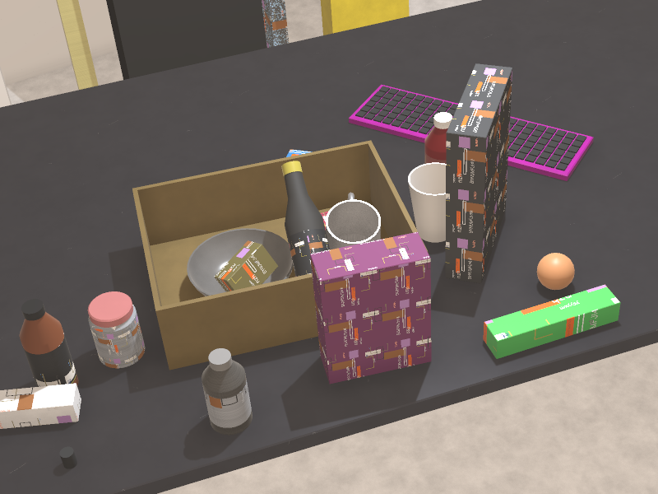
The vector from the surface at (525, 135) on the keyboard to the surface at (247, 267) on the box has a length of 2.1 feet.
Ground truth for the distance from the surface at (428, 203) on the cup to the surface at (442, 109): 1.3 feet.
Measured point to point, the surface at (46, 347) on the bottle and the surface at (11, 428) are 0.5 feet apart.
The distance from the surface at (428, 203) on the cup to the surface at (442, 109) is 1.3 feet.
